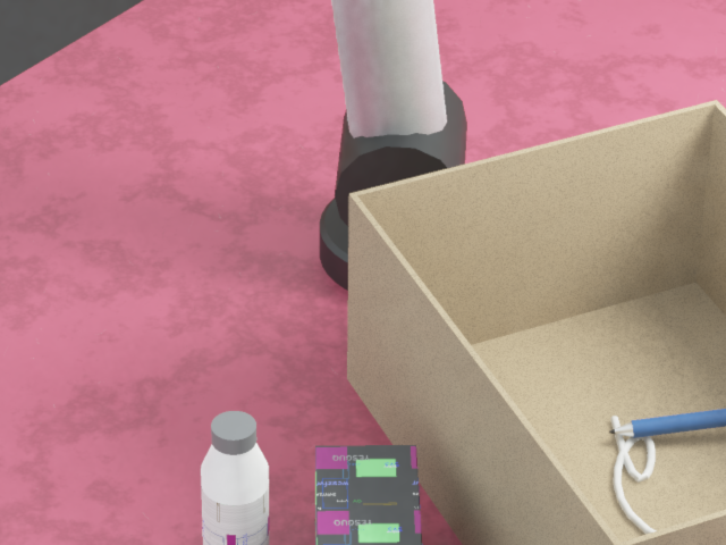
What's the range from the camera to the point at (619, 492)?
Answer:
Roughly 6.6 ft.
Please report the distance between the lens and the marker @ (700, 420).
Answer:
The marker @ (700, 420) sits about 6.7 ft away.
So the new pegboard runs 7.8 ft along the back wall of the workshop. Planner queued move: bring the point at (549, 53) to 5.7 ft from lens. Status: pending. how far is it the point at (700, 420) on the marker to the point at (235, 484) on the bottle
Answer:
Roughly 1.2 ft.
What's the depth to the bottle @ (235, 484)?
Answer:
About 6.2 ft.
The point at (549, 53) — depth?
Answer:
Close to 8.1 ft.
